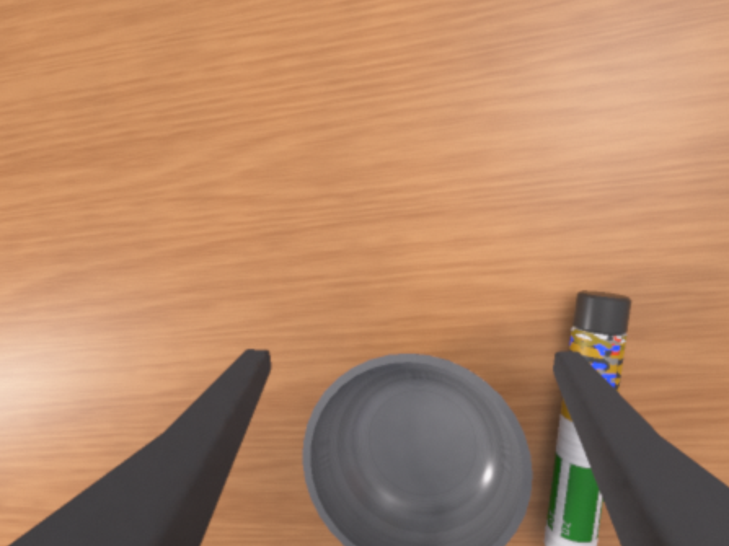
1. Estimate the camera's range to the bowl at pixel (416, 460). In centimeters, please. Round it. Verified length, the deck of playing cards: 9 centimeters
~19 centimeters.
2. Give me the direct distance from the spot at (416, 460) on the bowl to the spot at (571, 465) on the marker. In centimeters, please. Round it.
~6 centimeters.
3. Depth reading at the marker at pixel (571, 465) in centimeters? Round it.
~16 centimeters.
